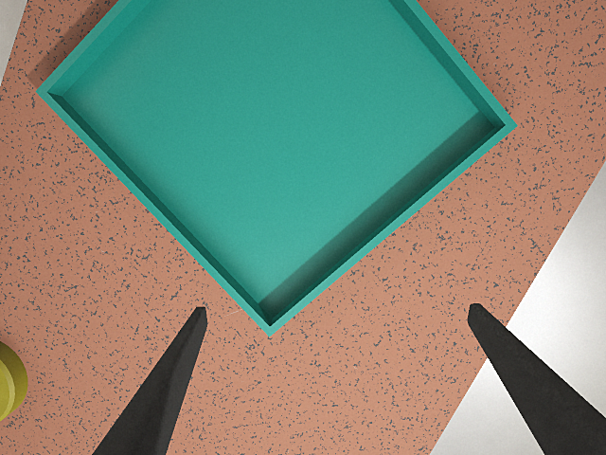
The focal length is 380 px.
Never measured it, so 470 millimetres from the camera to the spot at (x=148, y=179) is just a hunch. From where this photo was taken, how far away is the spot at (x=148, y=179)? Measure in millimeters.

around 347 millimetres

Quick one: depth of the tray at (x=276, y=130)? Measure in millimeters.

around 336 millimetres

